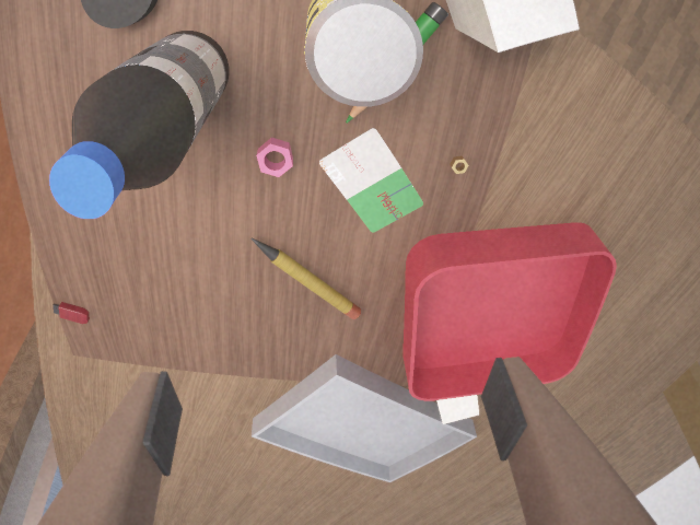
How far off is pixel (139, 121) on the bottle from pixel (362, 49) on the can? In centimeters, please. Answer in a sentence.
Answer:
That's roughly 10.3 cm.
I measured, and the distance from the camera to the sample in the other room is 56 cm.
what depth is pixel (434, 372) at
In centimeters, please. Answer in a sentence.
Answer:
It's 52.2 cm away.
